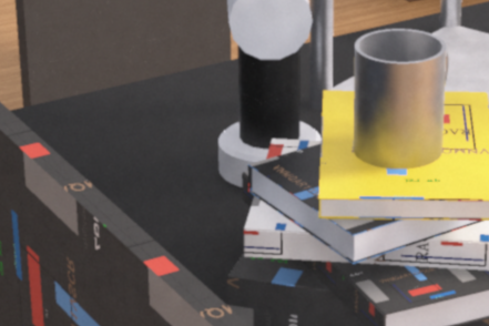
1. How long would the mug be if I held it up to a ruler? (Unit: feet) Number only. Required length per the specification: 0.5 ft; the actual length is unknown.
0.3
